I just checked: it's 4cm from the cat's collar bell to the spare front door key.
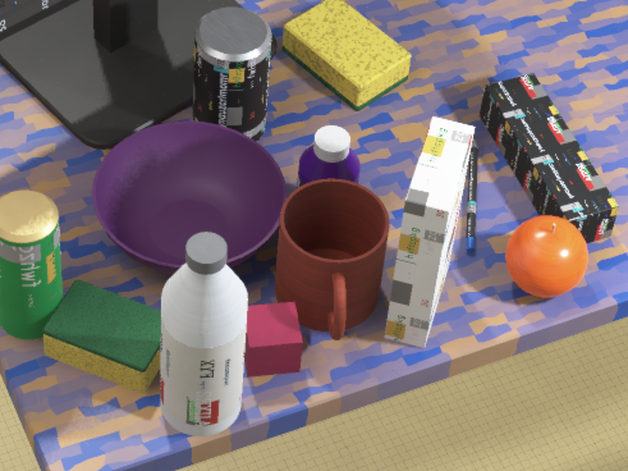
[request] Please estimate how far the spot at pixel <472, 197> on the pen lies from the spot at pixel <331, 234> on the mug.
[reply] roughly 14cm
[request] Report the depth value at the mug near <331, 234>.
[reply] roughly 170cm
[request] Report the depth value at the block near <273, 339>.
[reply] roughly 160cm
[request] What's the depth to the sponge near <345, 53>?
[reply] roughly 183cm
